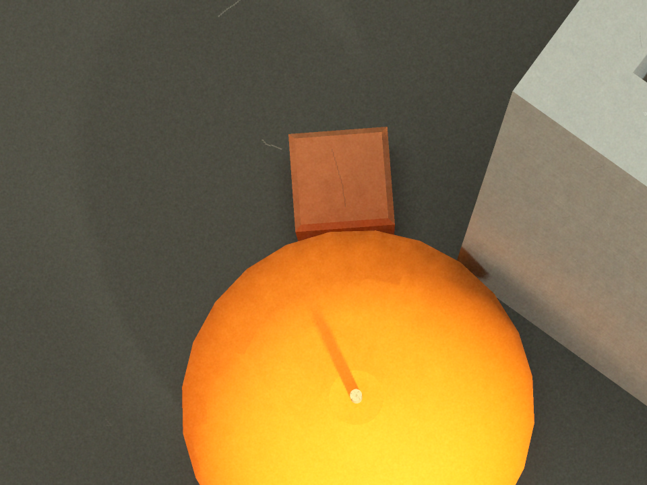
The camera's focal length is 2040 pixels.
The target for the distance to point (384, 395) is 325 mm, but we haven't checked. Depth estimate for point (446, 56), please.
519 mm.
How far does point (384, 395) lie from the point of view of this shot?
434 mm.
